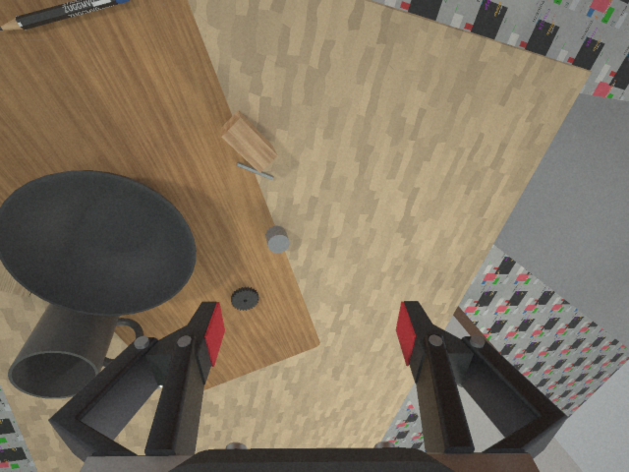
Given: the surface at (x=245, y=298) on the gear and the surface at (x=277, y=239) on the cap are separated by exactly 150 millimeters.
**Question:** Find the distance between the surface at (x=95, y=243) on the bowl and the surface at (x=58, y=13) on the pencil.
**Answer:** about 287 millimeters

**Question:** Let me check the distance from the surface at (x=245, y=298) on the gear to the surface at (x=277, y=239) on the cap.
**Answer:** 150 millimeters

